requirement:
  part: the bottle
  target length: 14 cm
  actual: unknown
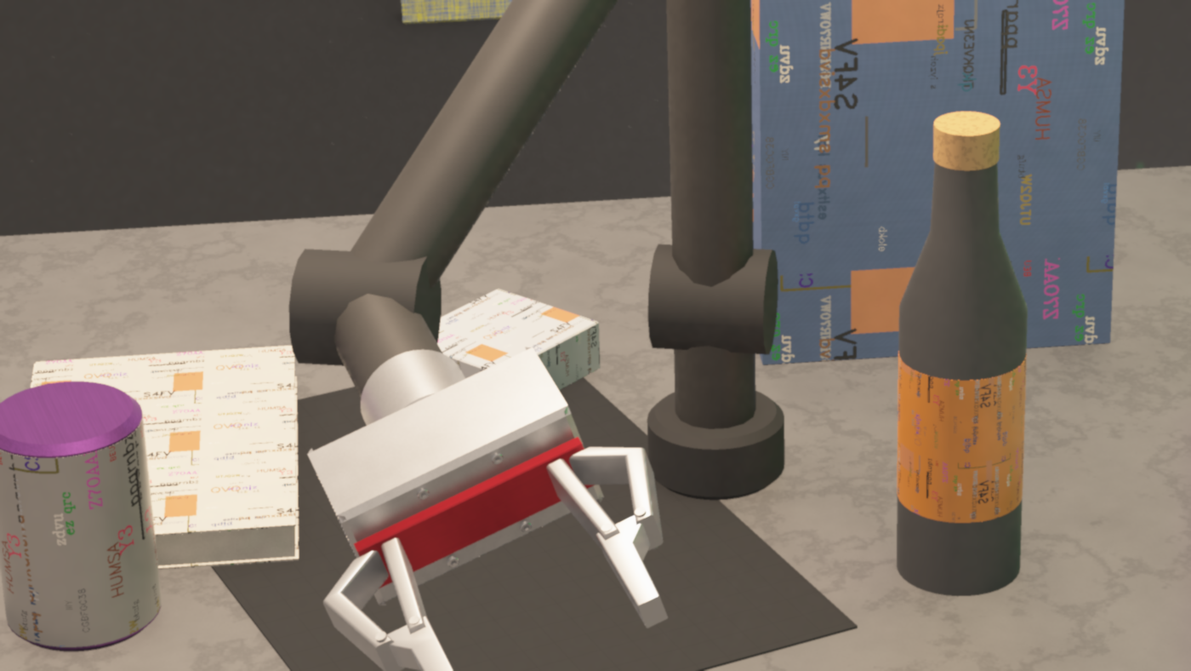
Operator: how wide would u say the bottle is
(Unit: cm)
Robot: 6 cm
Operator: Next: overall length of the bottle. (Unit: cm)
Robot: 24 cm
